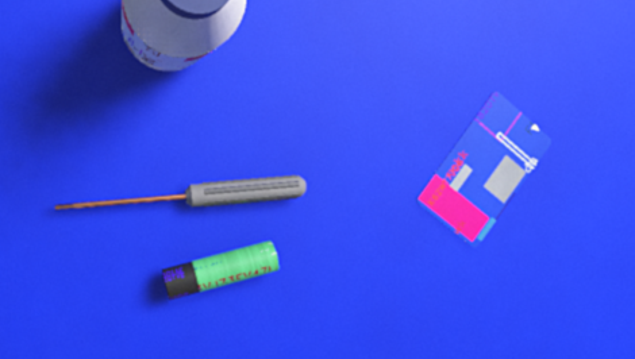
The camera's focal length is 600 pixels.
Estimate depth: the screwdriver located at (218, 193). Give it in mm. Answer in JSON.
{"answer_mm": 333}
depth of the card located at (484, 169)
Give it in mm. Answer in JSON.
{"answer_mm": 399}
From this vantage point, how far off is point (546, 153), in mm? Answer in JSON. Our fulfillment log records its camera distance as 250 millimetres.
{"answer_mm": 250}
